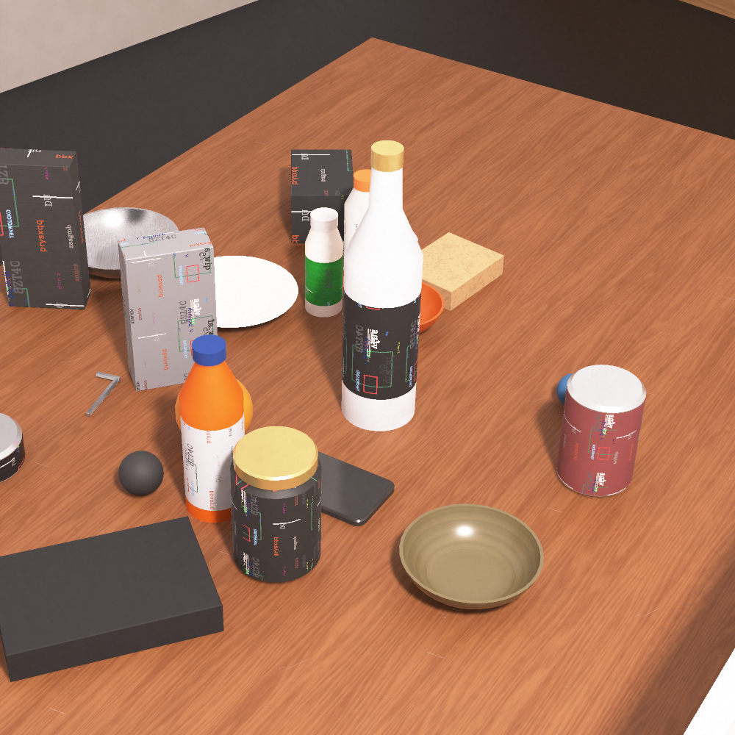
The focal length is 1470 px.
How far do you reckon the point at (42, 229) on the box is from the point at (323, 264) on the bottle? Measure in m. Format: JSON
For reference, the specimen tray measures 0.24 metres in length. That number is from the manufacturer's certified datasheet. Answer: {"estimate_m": 0.31}
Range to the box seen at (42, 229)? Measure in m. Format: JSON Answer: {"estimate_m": 1.6}
